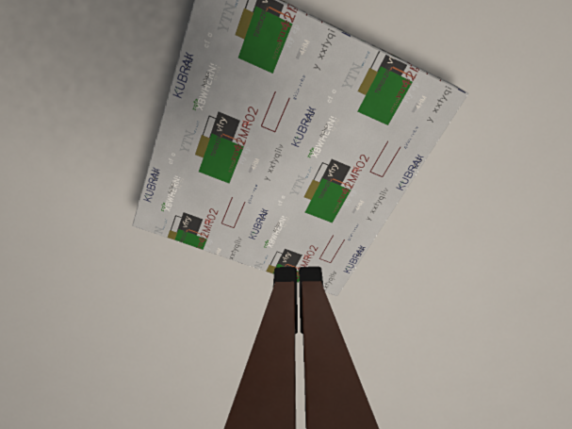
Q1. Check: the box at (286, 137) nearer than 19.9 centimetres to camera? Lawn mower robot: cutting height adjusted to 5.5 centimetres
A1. nope

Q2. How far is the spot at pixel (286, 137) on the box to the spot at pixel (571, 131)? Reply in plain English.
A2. The straight-line distance between the spot at pixel (286, 137) on the box and the spot at pixel (571, 131) is 20.8 centimetres.

